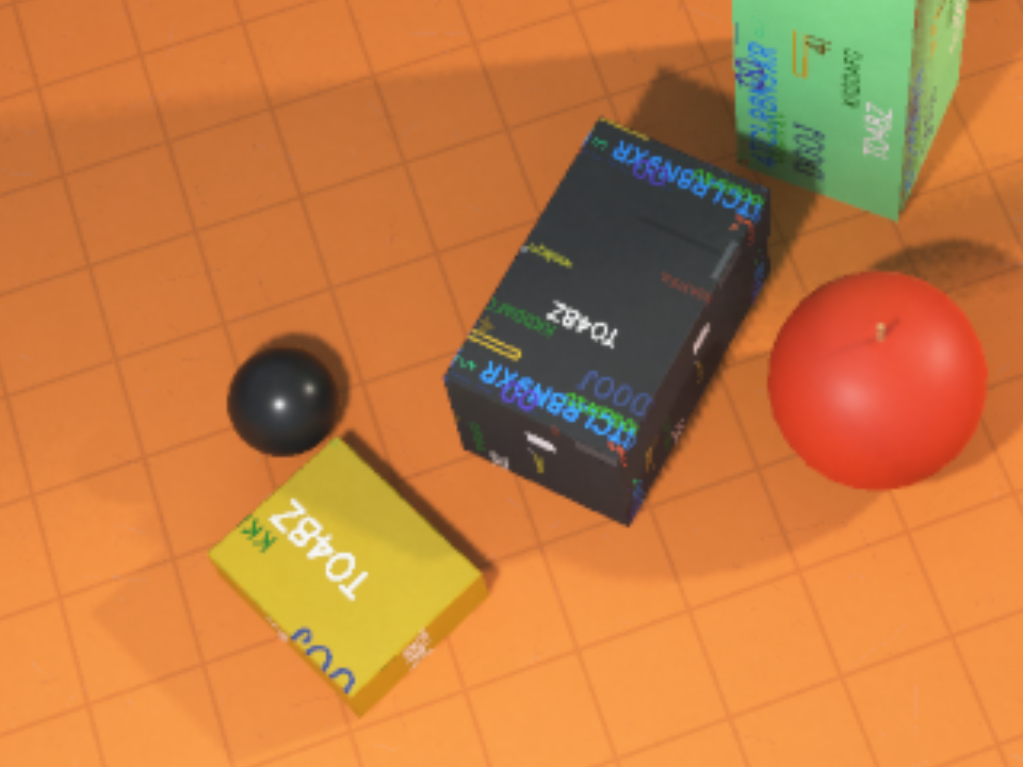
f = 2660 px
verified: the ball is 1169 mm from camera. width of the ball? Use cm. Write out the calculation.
Distance: about 116.9 cm (from the question)
Endpoints: (228, 401), (337, 401)
Span in pixels = 337 - 228 = 109 px
Actual span = distance * span in pixels / focal length = 116.9 * 109 / 2660 = 4.8 cm
